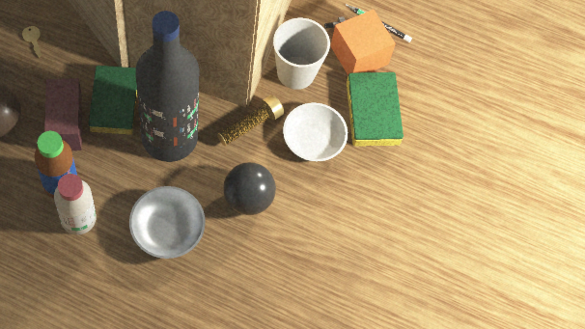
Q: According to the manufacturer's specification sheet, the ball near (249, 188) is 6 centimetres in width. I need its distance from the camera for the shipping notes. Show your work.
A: Real span ≈ 6.0 cm (as stated)
Endpoints: (231, 170), (268, 207)
Apparent span = √((268 - 231)² + (207 - 170)²) = 52 px
Focal length ≈ 1110 px
Distance = focal length × real span / apparent span = 1110 × 6.0 / 52 = 128.1 cm
